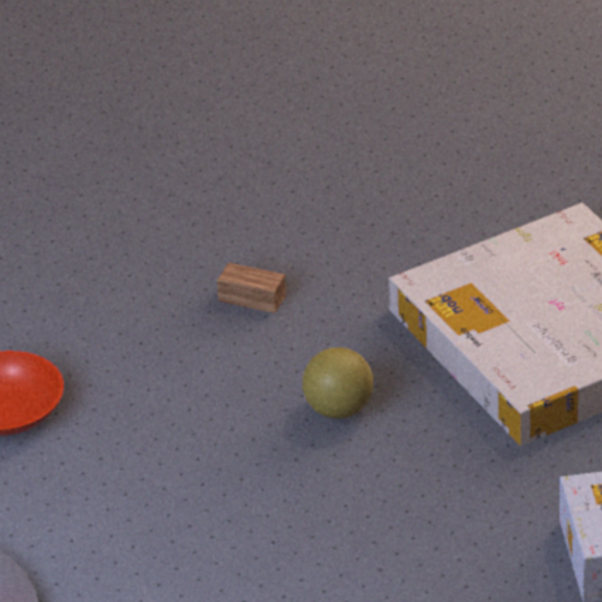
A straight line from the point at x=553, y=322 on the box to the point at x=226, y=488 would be 0.31 m long.
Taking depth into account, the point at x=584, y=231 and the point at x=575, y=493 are 0.35 m apart.
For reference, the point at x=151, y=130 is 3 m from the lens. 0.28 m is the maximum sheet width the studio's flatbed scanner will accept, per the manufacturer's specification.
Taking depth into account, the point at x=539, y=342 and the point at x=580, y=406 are 0.07 m apart.
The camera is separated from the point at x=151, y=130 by 3 m.
